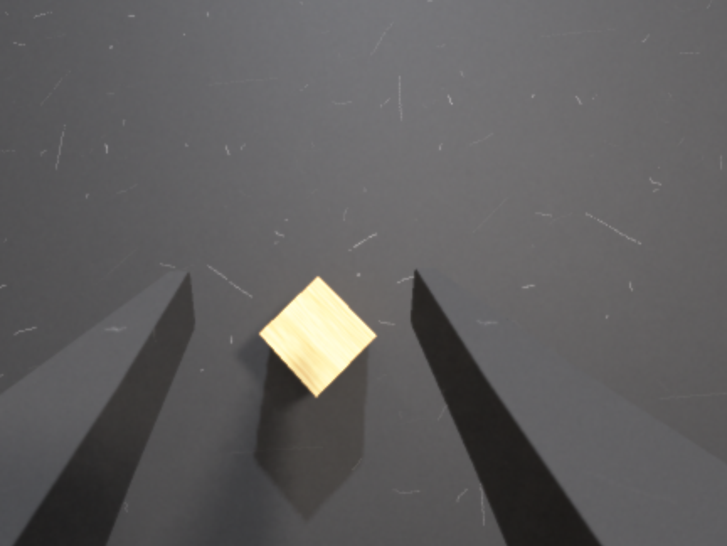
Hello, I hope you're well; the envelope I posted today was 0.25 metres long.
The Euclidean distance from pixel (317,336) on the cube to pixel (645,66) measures 0.25 metres.
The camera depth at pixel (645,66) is 0.26 metres.
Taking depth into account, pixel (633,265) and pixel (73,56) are 0.35 metres apart.
